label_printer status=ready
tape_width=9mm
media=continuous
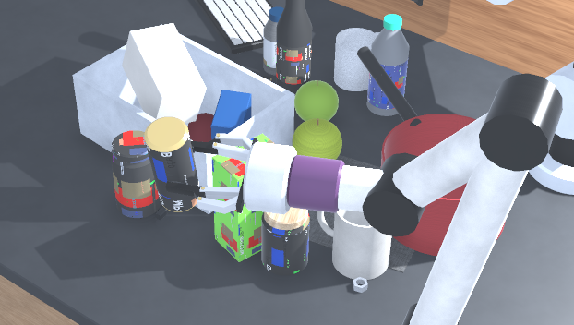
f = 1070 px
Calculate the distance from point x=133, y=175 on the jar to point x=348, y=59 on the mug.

480mm

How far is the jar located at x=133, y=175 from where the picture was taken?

1568mm

